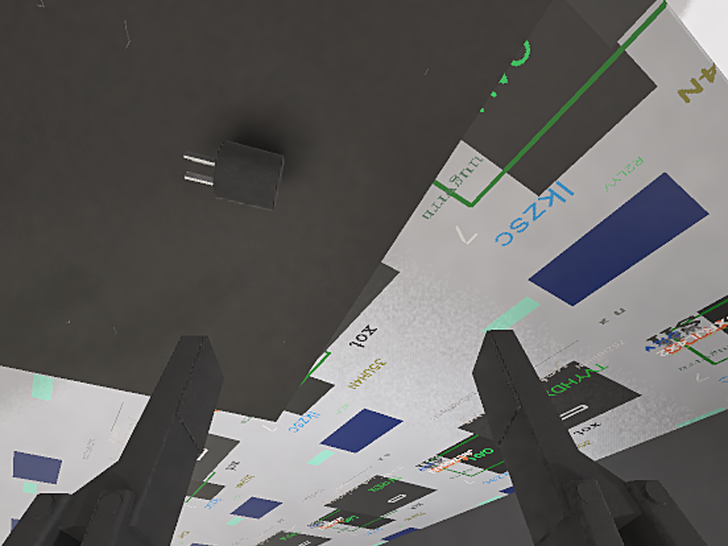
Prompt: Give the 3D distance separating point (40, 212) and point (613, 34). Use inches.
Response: 14.5

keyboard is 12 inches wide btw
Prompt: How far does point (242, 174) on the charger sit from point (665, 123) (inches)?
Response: 10

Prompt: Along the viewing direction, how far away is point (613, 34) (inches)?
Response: 7.8

